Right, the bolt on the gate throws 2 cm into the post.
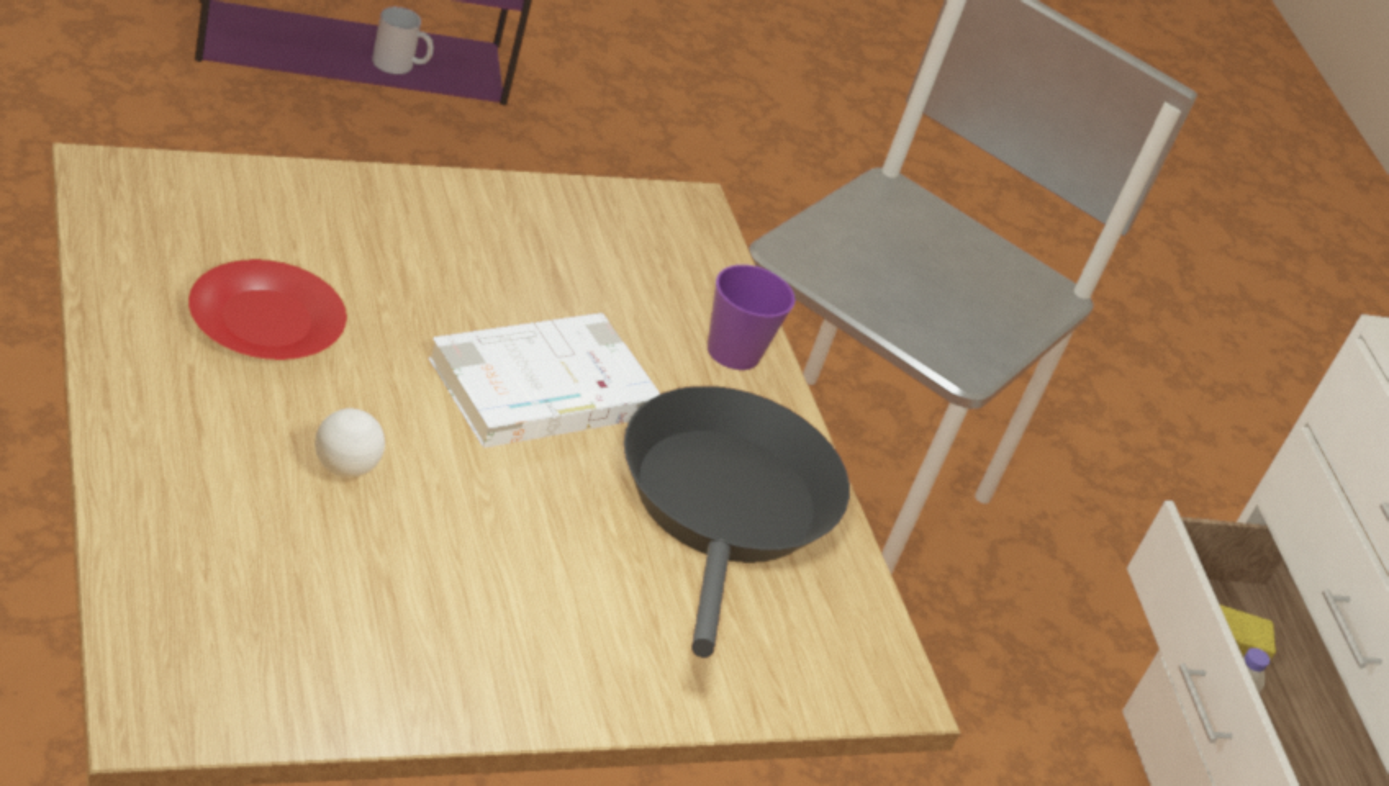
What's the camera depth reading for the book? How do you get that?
True size ≈ 20.9 cm
Edge pixels: (451, 394), (636, 361)
Apparent size = √((636 - 451)² + (394 - 361)²) = 188 px
Focal length ≈ 2020 px
Distance from the camera = focal length · true size / apparent size = 2020 · 20.9 / 188 = 224.6 cm
